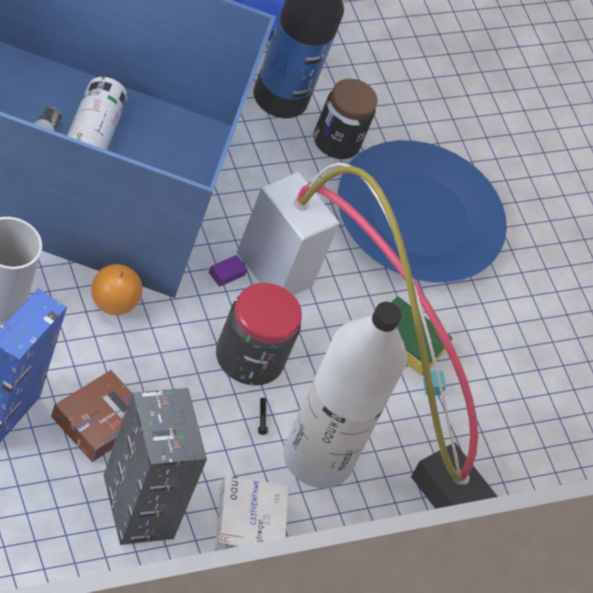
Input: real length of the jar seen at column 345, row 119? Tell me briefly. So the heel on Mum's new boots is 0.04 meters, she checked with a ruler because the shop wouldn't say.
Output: Looks like 0.11 meters.
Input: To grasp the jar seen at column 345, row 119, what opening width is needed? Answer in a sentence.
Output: I'd put it at 0.06 meters.
